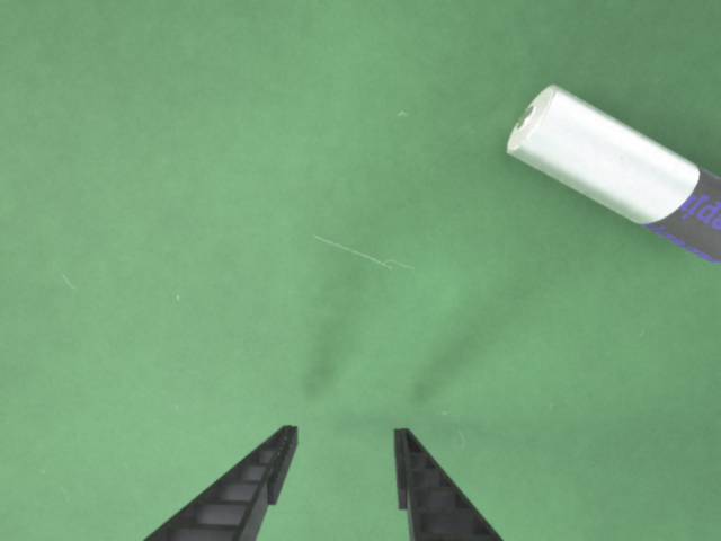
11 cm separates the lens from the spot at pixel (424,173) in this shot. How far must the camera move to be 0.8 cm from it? 10.2 cm
